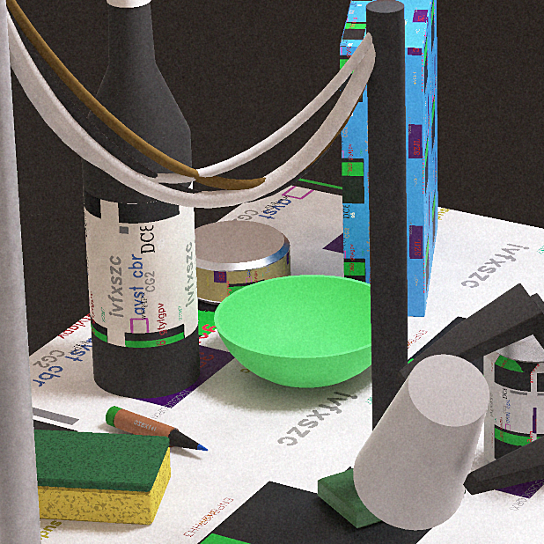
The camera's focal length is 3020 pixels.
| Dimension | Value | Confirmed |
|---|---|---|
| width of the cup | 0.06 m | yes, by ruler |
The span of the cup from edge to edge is 0.06 m.
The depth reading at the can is 2.28 m.
